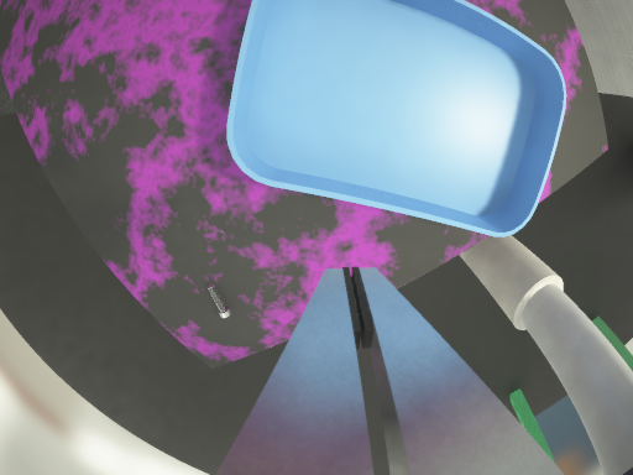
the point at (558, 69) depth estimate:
5 inches
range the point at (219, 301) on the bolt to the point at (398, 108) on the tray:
9.8 inches
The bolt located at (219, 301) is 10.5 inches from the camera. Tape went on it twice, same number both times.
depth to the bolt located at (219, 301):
10.5 inches
